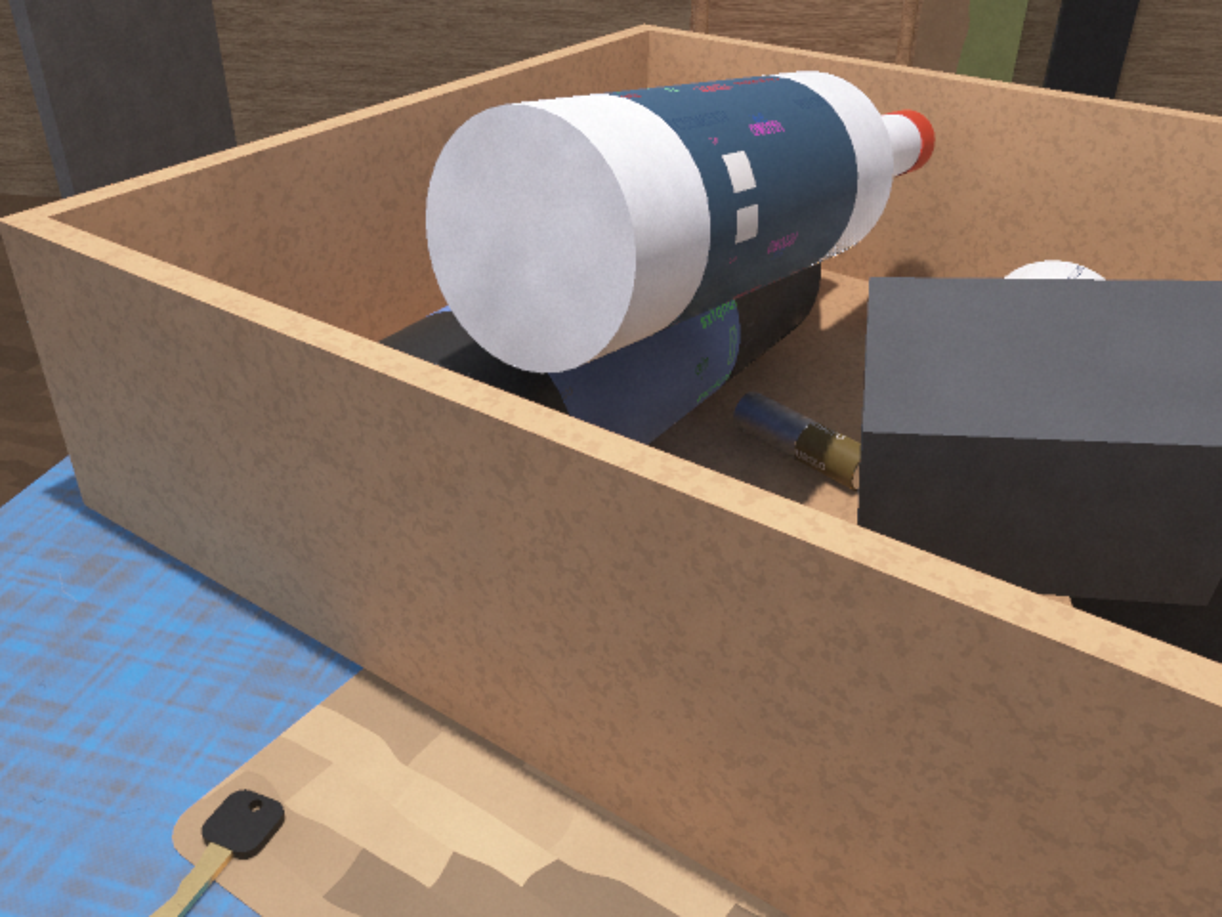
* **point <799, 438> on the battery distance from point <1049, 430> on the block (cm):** 20.6
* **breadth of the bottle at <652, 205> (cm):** 7.1
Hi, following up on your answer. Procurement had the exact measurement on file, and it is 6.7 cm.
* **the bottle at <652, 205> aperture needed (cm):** 6.7
